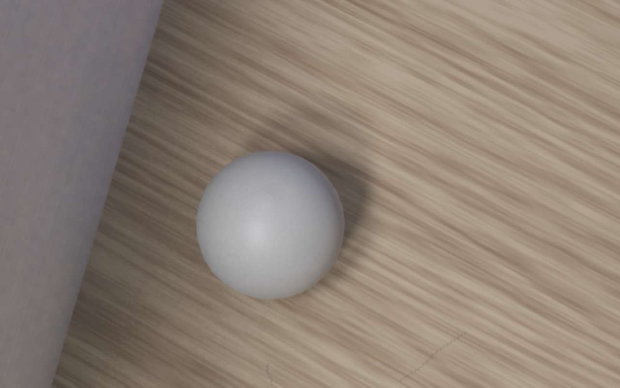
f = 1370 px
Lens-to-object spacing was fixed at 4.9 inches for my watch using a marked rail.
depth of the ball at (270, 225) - 19.6 inches
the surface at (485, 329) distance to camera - 21.2 inches
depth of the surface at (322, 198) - 20 inches
